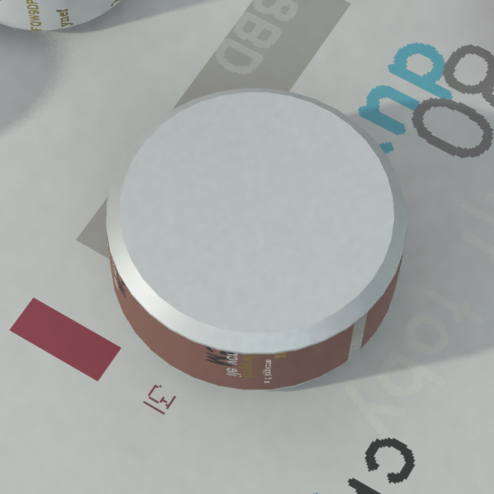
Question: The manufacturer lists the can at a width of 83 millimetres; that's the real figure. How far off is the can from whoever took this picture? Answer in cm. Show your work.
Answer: Real span = 8.3 cm (from the question)
Edges: (107, 239), (405, 239)
Span in pixels = 405 − 107 = 298 px
Focal length ≈ 1670 px
Depth = focal length × real span / span in pixels = 1670 × 8.3 / 298 = 46.5 cm
